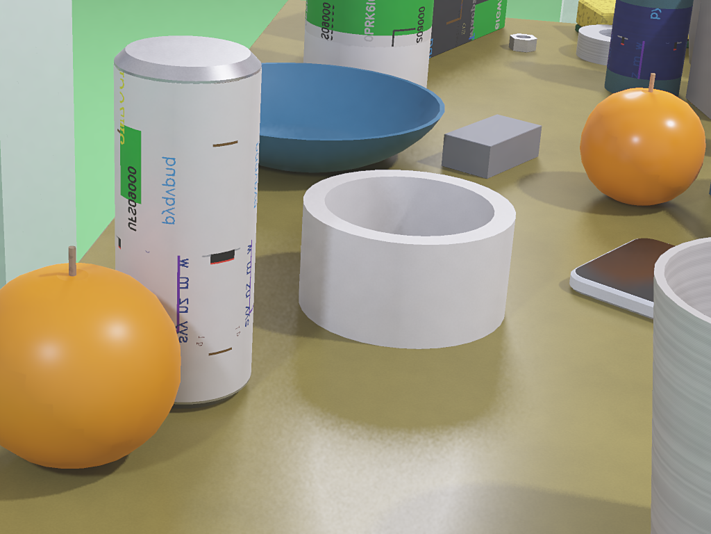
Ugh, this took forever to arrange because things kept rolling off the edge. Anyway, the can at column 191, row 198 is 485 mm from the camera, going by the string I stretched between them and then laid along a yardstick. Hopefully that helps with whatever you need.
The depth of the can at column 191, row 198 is 485 mm.
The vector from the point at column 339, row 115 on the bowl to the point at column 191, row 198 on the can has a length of 389 mm.
